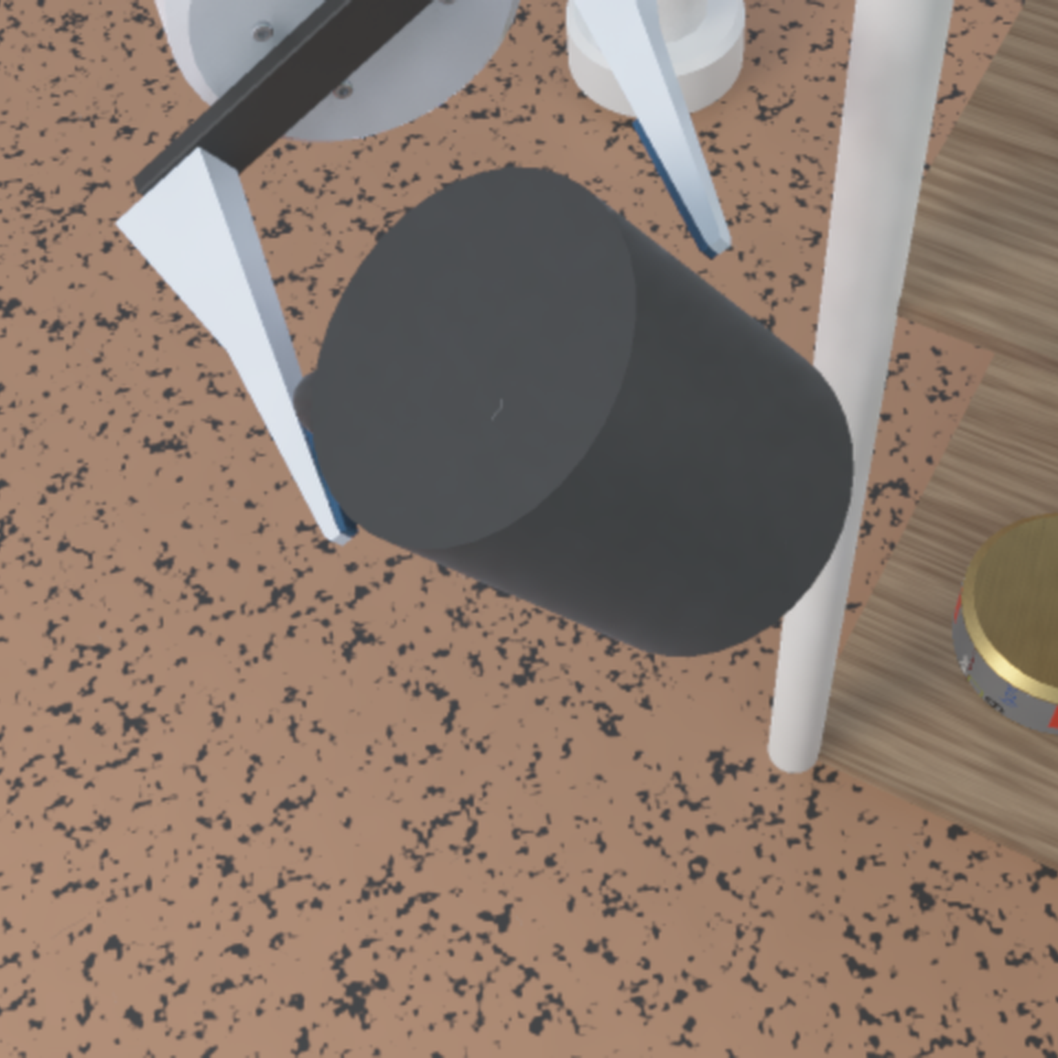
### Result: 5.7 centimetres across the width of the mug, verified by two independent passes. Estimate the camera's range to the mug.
About 24.8 centimetres

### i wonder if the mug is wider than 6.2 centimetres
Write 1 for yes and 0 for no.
0

